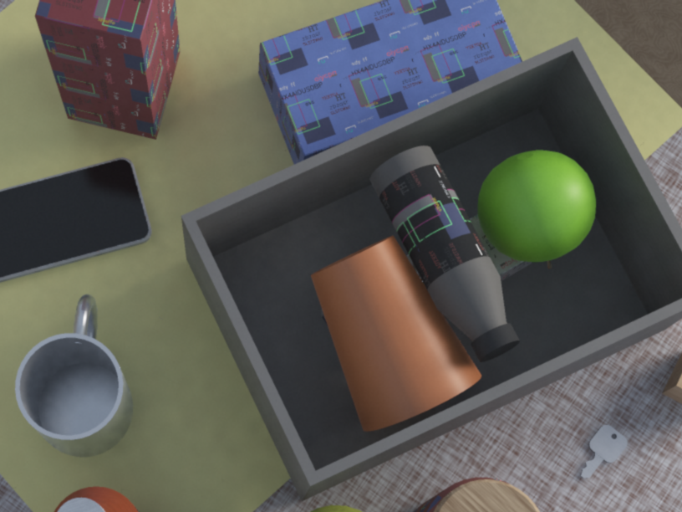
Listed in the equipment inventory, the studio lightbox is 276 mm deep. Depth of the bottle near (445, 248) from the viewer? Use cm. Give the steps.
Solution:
Physical span ≈ 15.3 cm
Edge pixels: (396, 155), (501, 354)
Span in the image = √((501 − 396)² + (354 − 155)²) = 225 px
Focal length ≈ 1480 px
Depth = focal length × physical span ÷ span in the image = 1480 × 15.3 ÷ 225 = 100.6 cm
